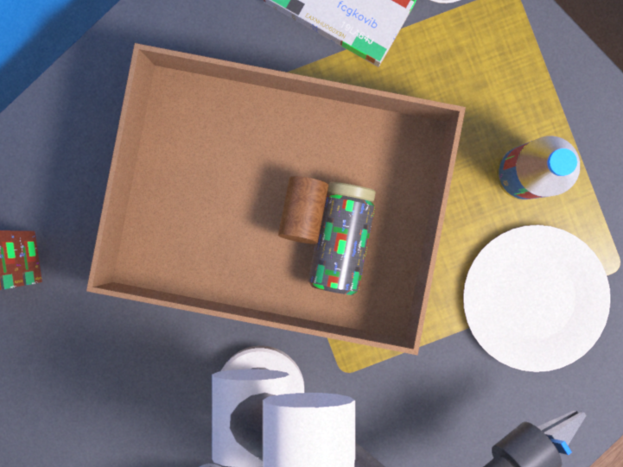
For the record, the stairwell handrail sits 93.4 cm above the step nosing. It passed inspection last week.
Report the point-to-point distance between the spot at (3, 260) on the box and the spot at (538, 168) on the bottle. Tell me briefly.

Straight line: 62.5 cm.

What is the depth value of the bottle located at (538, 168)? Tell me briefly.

111.1 cm.

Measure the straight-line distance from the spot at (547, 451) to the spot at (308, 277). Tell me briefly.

Looks like 36.4 cm.

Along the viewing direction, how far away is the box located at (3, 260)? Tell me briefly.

The depth is 114.8 cm.

